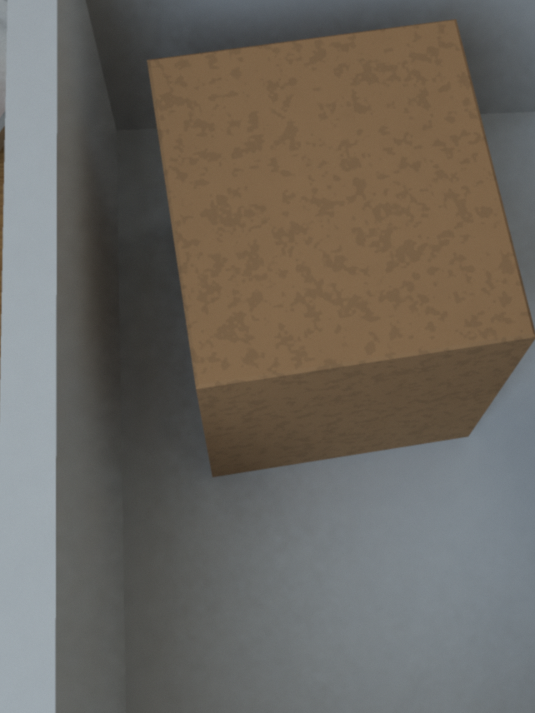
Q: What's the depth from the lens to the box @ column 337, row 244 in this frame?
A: 269 mm
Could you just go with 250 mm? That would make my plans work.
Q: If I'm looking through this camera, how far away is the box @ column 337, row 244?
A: 269 mm
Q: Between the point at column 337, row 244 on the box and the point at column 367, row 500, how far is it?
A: 103 mm
